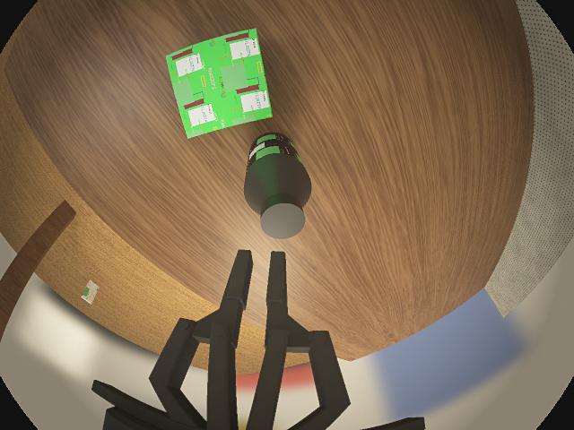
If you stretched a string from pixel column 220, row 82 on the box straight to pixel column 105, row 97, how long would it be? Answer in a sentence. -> My estimate is 18.7 centimetres.
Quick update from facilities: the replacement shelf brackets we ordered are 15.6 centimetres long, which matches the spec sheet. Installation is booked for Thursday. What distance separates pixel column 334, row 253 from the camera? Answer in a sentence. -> I'd say 37 centimetres.
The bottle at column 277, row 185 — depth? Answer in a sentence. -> That's 14.3 centimetres.
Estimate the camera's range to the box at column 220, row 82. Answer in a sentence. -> The camera is 14.6 centimetres from the box at column 220, row 82.
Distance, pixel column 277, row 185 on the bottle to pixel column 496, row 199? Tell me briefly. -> Just about 63.2 centimetres.
